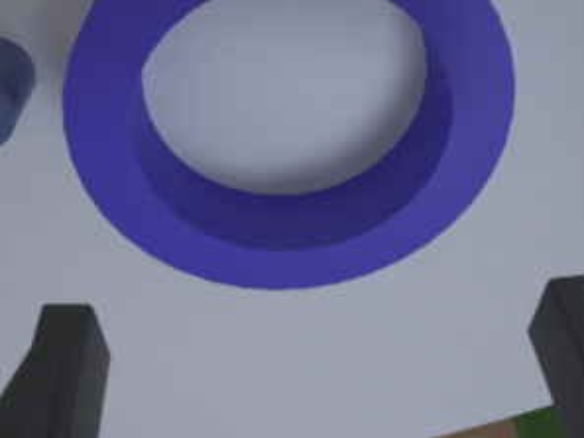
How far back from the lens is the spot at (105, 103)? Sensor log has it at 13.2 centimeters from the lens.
13.2 centimeters.
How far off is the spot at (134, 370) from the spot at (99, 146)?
12.9 centimeters.
